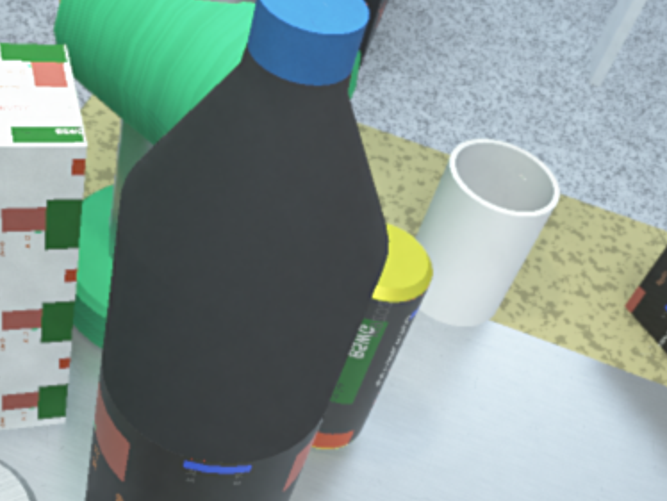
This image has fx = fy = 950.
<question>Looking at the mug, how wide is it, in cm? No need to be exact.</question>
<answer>7</answer>
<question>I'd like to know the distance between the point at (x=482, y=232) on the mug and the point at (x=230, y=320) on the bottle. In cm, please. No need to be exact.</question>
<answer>32</answer>
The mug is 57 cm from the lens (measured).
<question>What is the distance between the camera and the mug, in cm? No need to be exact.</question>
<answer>57</answer>
